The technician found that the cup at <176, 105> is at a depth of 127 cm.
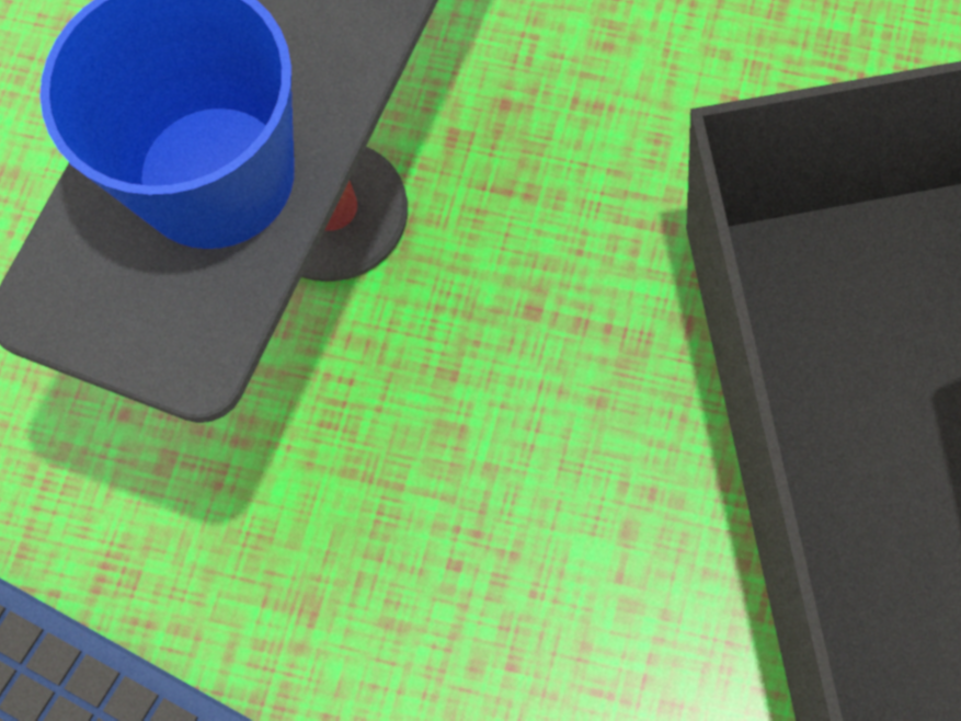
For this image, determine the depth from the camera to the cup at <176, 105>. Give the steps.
Depth: about 127.0 cm, as given
Answer: 127.0 cm
